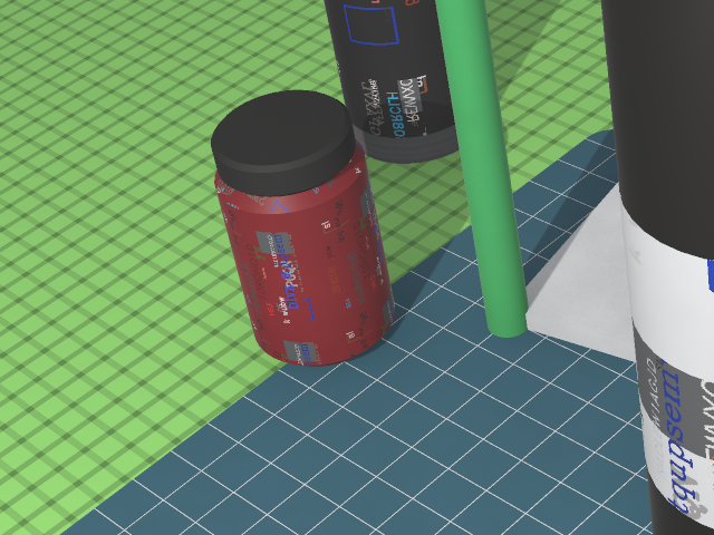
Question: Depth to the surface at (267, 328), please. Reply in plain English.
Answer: The depth of the surface at (267, 328) is 752 mm.

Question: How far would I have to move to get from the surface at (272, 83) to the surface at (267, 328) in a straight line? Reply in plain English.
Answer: From the surface at (272, 83) to the surface at (267, 328) it is 232 mm.

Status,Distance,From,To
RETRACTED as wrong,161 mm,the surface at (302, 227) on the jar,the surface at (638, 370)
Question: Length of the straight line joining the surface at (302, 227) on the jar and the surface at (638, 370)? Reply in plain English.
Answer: Between the surface at (302, 227) on the jar and the surface at (638, 370), the distance is 167 mm.

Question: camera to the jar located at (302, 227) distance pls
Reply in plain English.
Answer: The jar located at (302, 227) has a depth from the camera of 711 mm.

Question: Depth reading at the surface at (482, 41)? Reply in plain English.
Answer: The range from the camera to the surface at (482, 41) is 672 mm.

